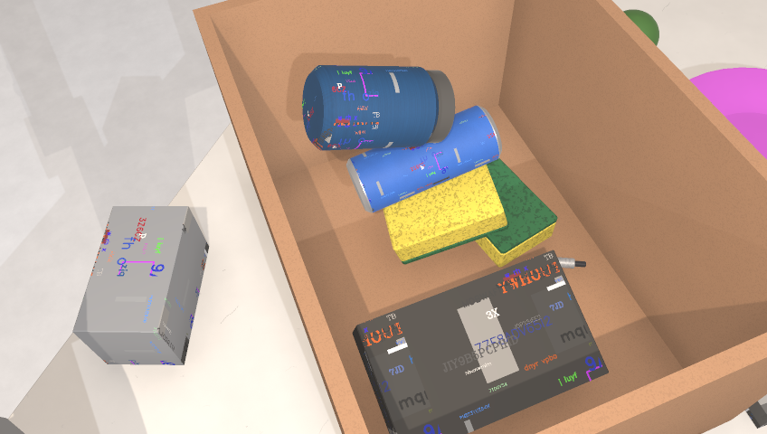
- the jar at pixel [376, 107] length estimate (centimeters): 12
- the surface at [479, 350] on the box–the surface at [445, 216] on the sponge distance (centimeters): 14
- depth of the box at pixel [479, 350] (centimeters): 48
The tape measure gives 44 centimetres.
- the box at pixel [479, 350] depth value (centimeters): 44
